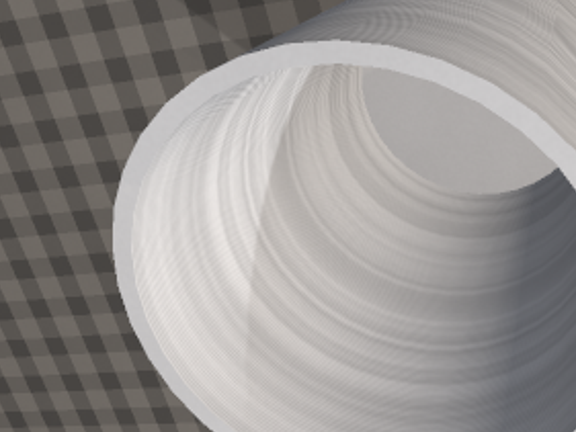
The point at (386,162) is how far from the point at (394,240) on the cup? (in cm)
A string stretched from the point at (394,240) on the cup to the point at (386,162) would measure 2.1 cm.
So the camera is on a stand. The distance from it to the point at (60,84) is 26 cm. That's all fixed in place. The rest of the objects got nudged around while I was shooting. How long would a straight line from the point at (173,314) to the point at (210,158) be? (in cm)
Measured point to point, the point at (173,314) and the point at (210,158) are 2.5 cm apart.
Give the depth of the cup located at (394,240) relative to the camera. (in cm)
The z-distance from the camera to the cup located at (394,240) is 21.8 cm.
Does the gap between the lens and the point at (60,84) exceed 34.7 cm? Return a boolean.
False
